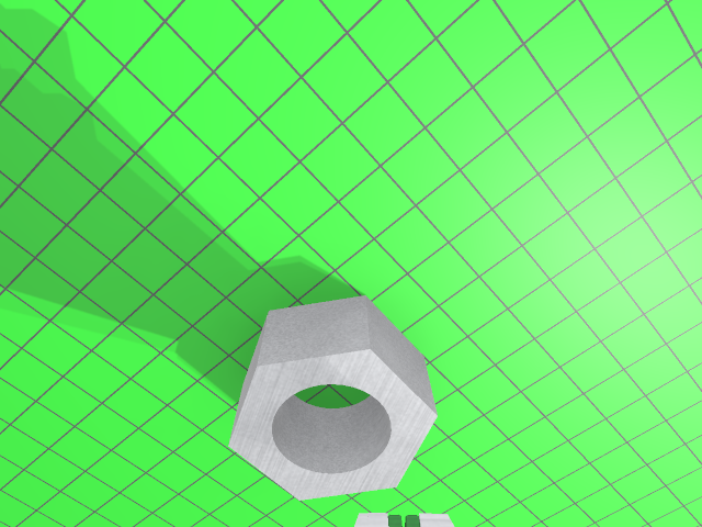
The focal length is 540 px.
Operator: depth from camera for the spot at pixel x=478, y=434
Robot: 14.1 centimetres
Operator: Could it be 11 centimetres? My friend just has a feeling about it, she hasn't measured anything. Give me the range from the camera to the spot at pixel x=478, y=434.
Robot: 14.1 centimetres
